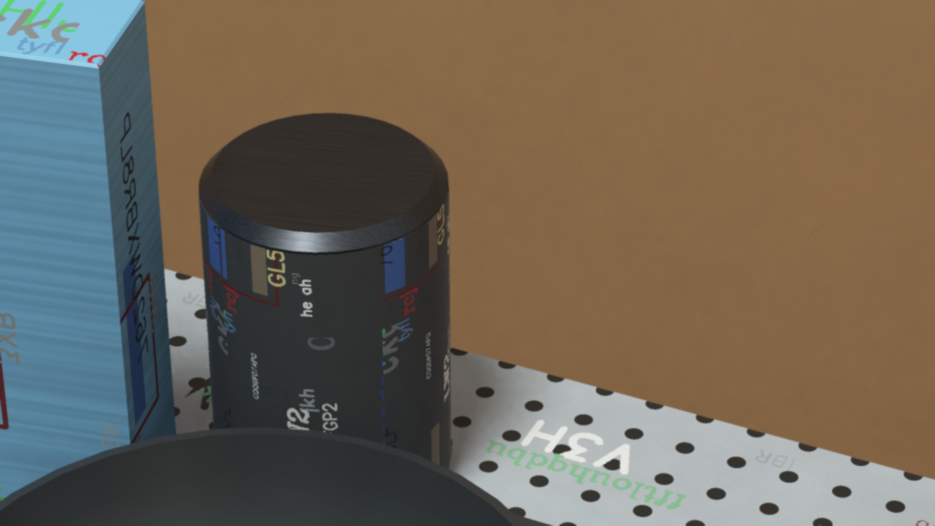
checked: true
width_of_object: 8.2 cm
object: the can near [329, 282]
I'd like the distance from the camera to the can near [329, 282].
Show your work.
Real size = 8.2 cm (given)
Edges: (204, 292), (449, 290)
Apparent size = √((449 - 204)² + (292 - 290)²) = 245 px
Focal length ≈ 3020 px
Distance = focal length × real size / apparent size = 3020 × 8.2 / 245 = 101.1 cm
